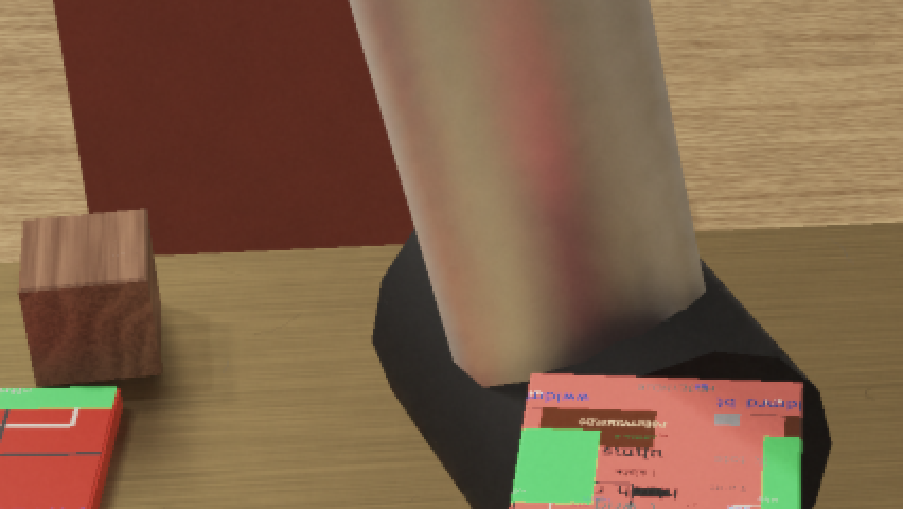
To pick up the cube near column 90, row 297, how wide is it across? Maybe 4.9 centimeters.
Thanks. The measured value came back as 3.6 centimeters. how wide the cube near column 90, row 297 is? 3.6 centimeters
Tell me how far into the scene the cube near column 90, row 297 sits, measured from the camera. It's 68.2 centimeters away.
